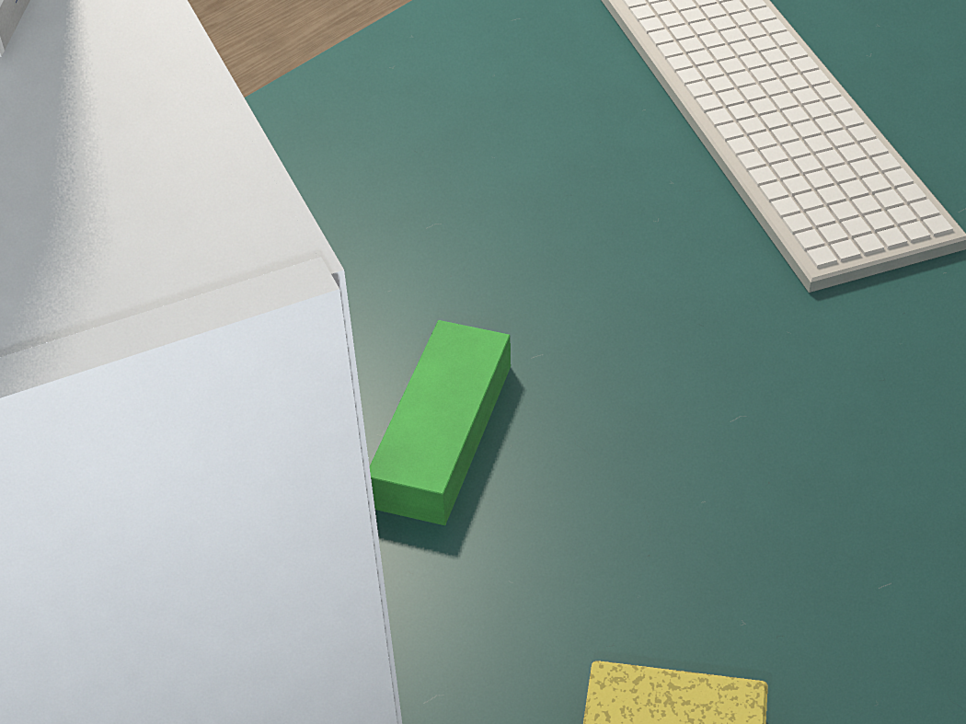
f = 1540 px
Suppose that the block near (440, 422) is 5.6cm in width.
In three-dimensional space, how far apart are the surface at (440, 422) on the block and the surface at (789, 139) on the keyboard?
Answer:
about 39.3cm
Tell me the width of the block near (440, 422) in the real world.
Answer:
5.6cm
